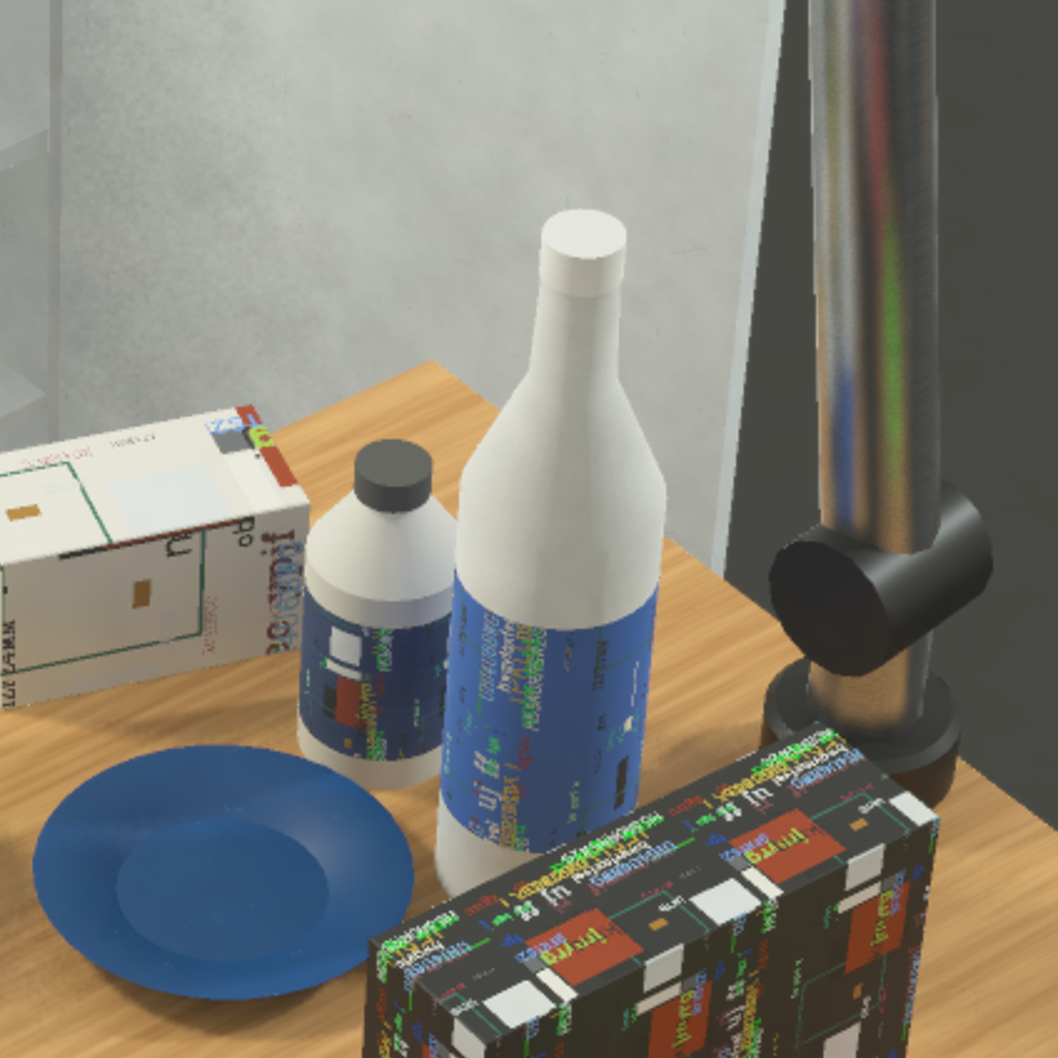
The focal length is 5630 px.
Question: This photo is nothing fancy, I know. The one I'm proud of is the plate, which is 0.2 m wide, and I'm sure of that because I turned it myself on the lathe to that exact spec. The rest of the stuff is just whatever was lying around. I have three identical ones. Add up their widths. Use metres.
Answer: 0.6 m.

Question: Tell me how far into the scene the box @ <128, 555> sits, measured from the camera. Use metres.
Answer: ~3.05 m.

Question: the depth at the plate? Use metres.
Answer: ~2.99 m.

